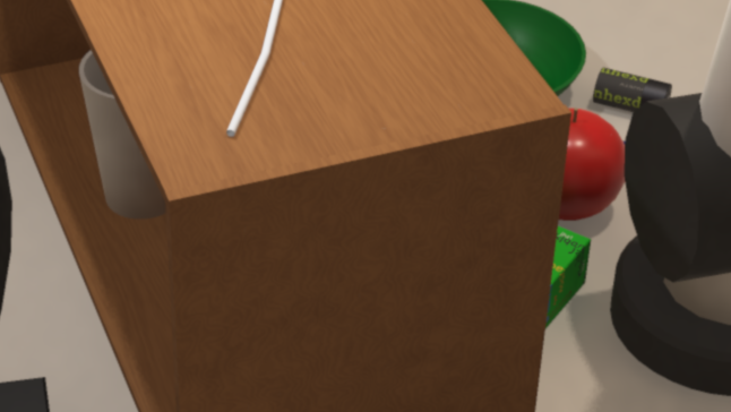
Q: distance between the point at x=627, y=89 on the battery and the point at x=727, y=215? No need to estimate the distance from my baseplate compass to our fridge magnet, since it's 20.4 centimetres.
29.8 centimetres.
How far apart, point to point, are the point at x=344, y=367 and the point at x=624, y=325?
22.5 centimetres.
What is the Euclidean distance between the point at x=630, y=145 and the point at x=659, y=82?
22.1 centimetres.
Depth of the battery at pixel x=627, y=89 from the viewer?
136.6 centimetres.
